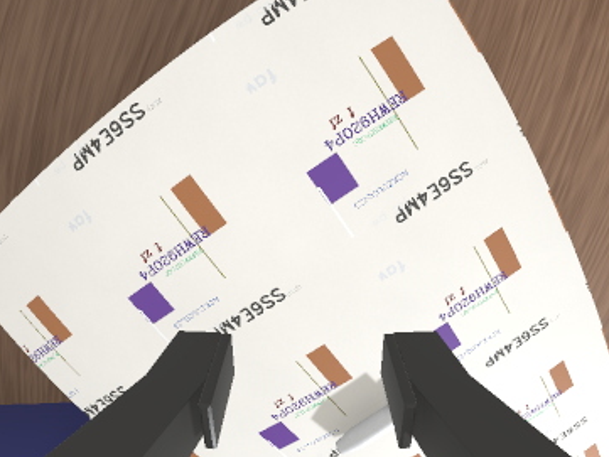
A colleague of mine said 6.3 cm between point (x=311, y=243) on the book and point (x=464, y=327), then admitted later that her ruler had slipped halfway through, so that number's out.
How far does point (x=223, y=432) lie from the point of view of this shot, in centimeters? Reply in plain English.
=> Estimated at 14.1 cm.
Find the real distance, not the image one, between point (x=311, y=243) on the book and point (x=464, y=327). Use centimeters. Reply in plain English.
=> Close to 5.5 cm.
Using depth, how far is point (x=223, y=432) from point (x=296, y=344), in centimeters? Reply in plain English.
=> Estimated: 4.2 cm.
